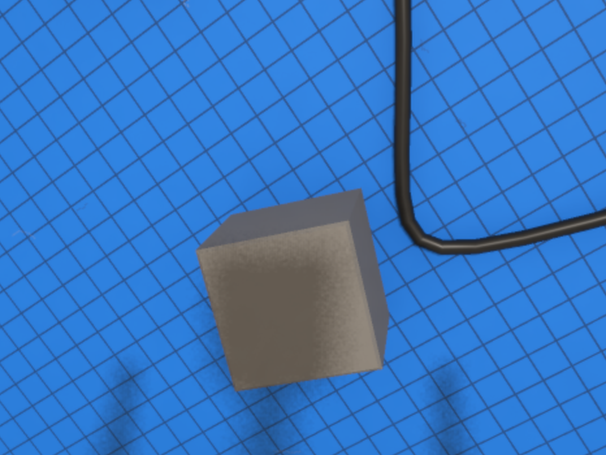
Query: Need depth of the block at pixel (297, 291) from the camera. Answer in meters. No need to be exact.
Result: It's 0.23 metres away.
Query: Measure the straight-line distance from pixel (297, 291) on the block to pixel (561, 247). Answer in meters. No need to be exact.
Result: My estimate is 0.09 metres.
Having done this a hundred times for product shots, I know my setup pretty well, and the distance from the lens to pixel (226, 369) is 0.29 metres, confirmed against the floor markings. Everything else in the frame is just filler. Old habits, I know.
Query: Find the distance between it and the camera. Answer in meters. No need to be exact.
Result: 0.29 metres from the camera.
